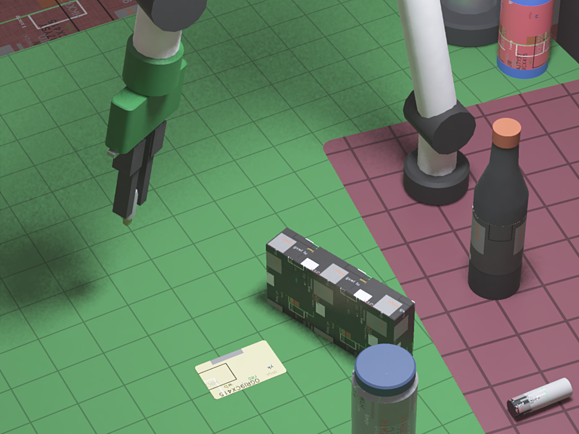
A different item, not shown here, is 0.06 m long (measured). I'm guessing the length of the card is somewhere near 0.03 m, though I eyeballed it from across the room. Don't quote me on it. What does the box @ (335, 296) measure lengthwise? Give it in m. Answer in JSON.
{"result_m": 0.19}
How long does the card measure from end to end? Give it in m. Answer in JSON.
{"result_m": 0.09}
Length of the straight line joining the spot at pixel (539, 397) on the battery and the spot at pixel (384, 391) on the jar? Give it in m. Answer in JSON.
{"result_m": 0.23}
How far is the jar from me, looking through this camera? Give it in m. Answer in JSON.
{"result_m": 1.88}
